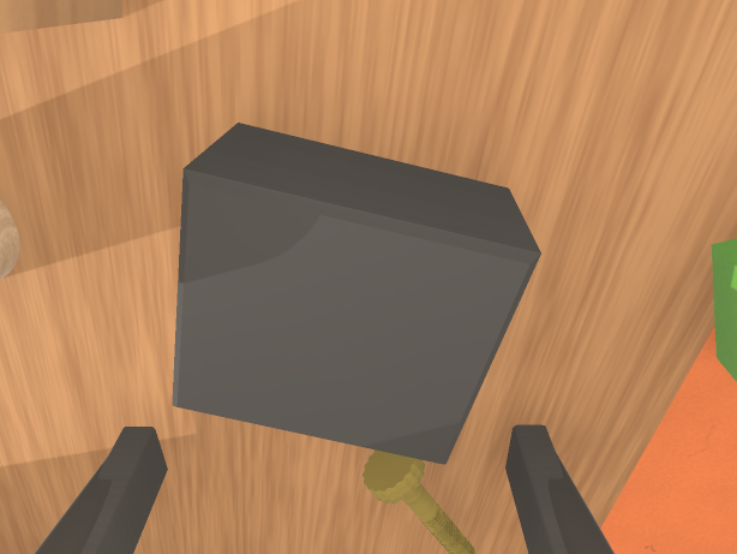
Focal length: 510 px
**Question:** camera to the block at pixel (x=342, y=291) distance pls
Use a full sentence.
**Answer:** The camera sees the block at pixel (x=342, y=291) at a depth of 7.4 centimetres.

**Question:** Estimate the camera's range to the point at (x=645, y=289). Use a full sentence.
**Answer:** The distance between the lens and the point at (x=645, y=289) is 10.2 centimetres.

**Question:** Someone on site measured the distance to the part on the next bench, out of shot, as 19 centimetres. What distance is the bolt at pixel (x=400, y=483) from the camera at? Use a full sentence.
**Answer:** The distance between the lens and the bolt at pixel (x=400, y=483) is 11.6 centimetres.

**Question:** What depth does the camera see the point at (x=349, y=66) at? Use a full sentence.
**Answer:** The range from the camera to the point at (x=349, y=66) is 8.5 centimetres.

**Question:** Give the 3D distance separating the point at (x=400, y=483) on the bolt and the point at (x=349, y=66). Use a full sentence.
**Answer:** The vector from the point at (x=400, y=483) on the bolt to the point at (x=349, y=66) has a length of 8.7 centimetres.

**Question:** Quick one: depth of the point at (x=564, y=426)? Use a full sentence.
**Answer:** Relative to the camera, the point at (x=564, y=426) sits at a depth of 12.2 centimetres.

